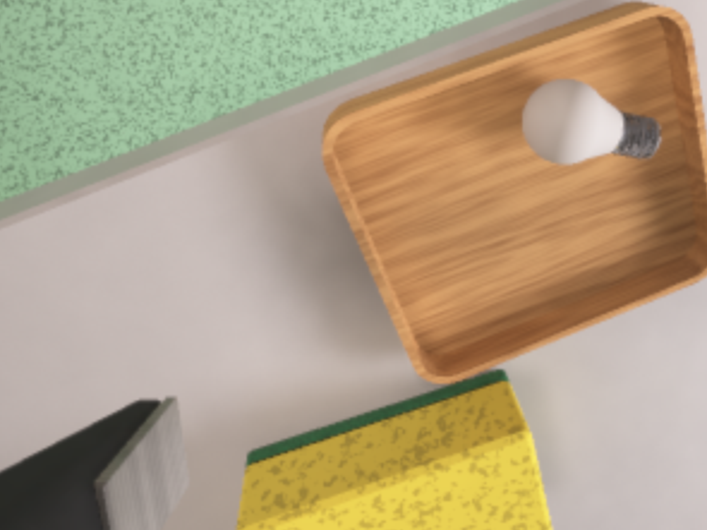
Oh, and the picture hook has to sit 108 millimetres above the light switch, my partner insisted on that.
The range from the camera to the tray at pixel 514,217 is 203 millimetres.
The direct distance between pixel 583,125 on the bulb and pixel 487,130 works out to 35 millimetres.
